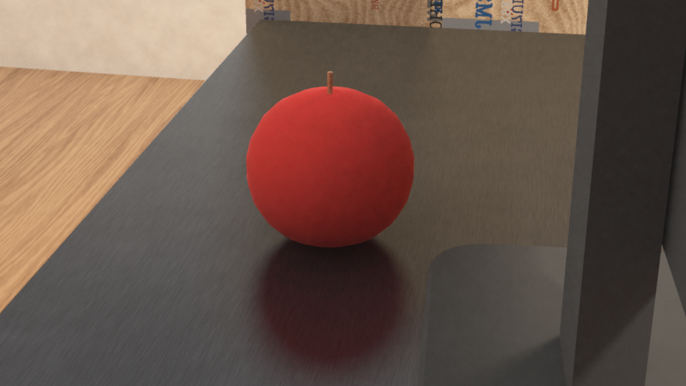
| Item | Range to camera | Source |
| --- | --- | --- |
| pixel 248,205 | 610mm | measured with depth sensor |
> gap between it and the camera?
610mm.
